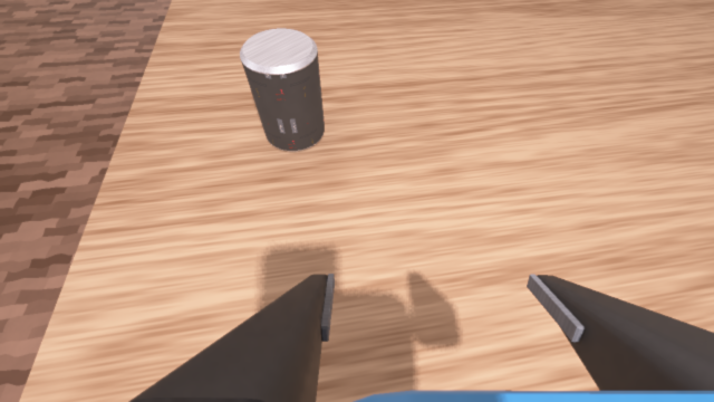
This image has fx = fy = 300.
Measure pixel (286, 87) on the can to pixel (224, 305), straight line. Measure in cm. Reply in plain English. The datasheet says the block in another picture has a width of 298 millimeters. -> As the crow flies, pixel (286, 87) on the can to pixel (224, 305) is 20.5 cm.
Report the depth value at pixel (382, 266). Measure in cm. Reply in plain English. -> Measured from the camera, pixel (382, 266) is 28.1 cm away.
